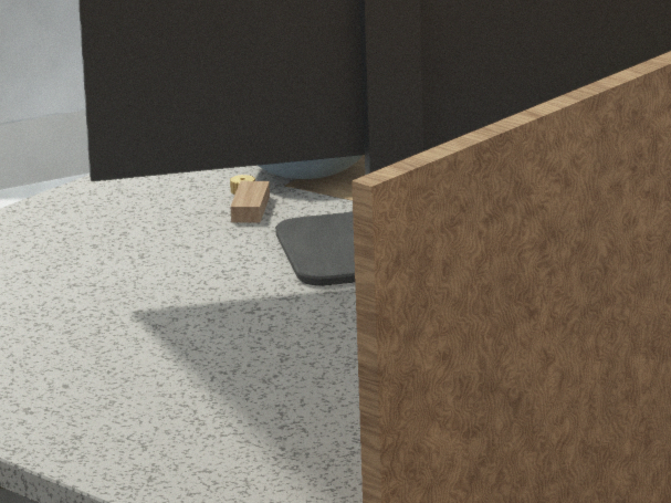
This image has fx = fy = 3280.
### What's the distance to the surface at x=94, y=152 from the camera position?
approximately 3.22 metres

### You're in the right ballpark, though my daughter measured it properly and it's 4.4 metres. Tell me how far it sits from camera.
4.4 metres

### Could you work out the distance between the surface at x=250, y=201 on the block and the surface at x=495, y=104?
approximately 0.4 metres

